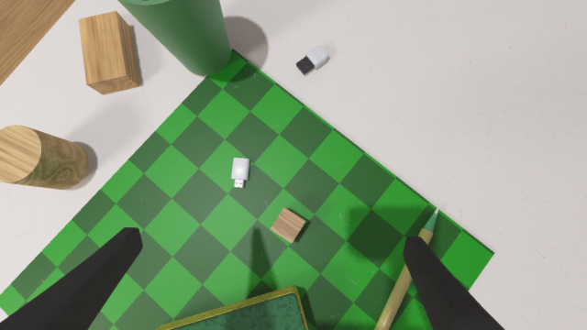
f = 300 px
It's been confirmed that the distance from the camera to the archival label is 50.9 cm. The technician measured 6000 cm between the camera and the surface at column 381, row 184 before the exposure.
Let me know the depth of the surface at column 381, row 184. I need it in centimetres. About 25.1 cm, going by the photo. Is 6000 cm a typo?
